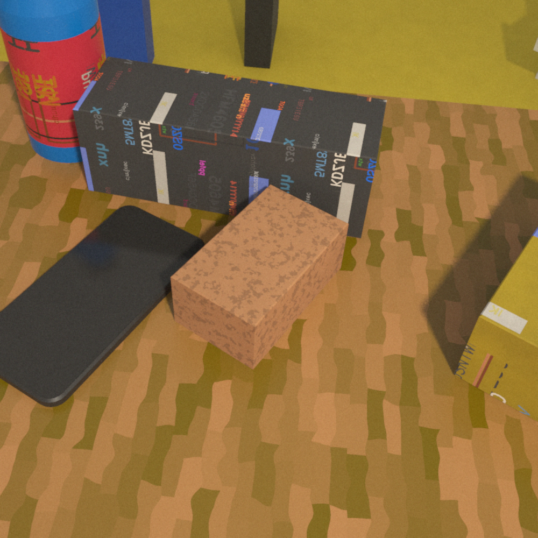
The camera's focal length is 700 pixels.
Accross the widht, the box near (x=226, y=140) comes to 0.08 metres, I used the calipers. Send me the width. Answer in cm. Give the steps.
True size = 8.0 cm, as given
Answer: 8.0 cm
